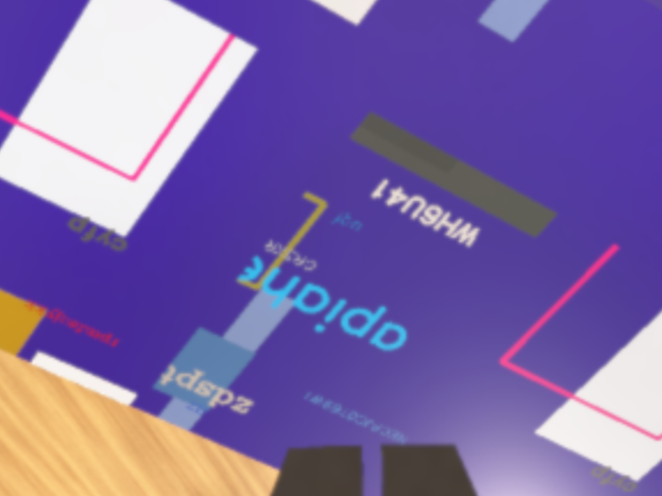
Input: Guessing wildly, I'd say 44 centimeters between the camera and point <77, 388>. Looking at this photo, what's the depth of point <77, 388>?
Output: 25 centimeters
